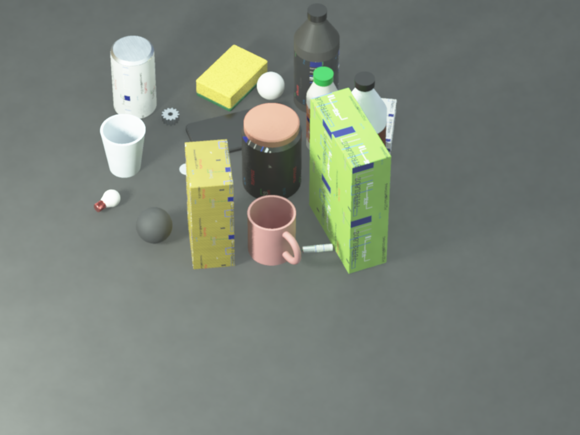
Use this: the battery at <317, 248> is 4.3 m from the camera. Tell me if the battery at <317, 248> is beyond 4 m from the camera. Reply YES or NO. YES
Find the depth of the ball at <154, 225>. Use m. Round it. about 4.3 m
